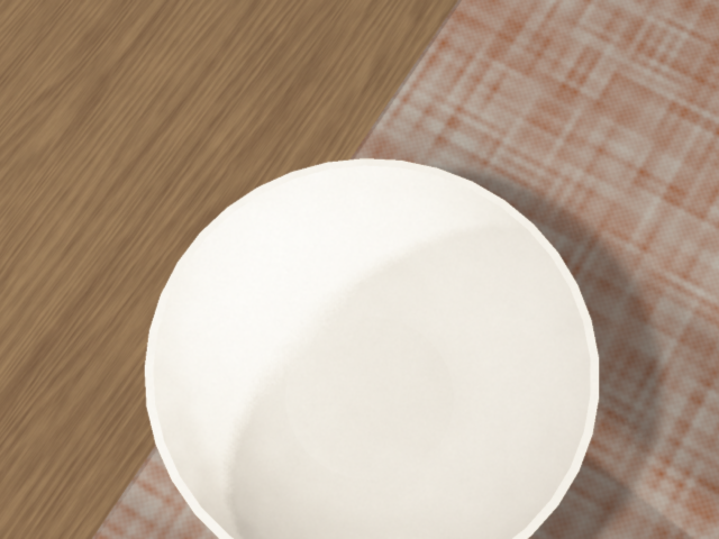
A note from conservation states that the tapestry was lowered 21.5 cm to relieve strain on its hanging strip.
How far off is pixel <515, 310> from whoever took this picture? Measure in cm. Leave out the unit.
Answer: 46.6
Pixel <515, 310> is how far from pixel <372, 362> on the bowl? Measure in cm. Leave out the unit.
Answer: 6
